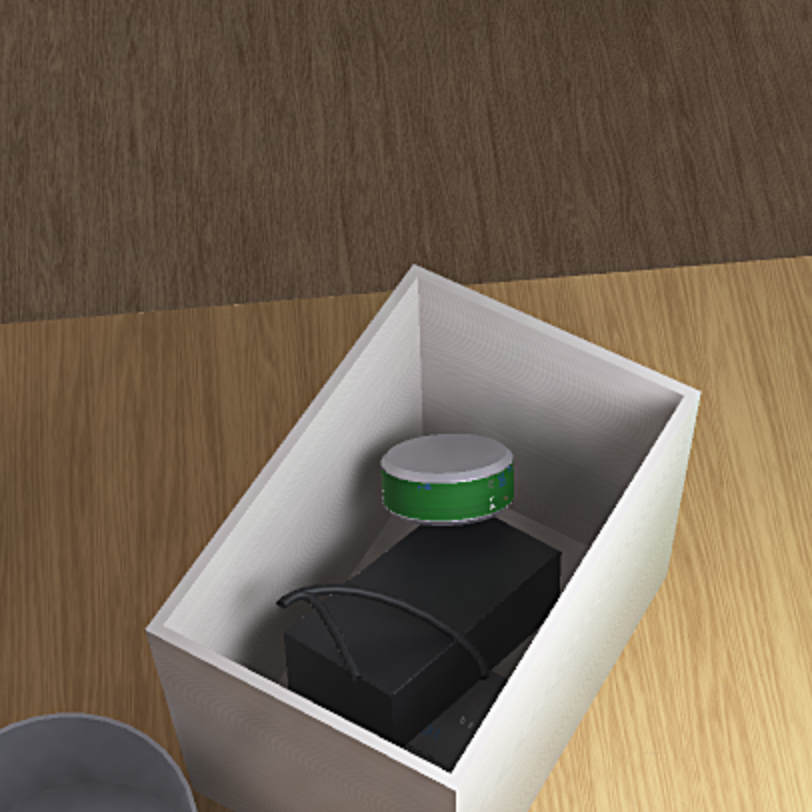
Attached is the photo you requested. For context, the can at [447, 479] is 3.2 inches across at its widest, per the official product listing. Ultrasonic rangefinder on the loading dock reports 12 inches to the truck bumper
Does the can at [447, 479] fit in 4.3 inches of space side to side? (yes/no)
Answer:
Yes.
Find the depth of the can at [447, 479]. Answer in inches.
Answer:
~46.2 inches.
